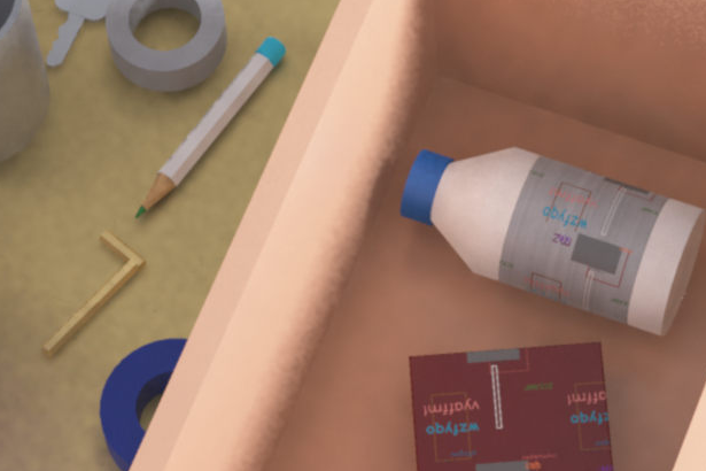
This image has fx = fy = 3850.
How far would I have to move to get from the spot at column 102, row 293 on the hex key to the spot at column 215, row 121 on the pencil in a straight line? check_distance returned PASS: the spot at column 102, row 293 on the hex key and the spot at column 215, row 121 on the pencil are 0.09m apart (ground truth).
0.09m
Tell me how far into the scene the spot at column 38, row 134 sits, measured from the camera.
1.65m
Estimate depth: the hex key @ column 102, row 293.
1.61m
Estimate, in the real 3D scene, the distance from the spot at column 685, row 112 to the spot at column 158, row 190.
0.22m
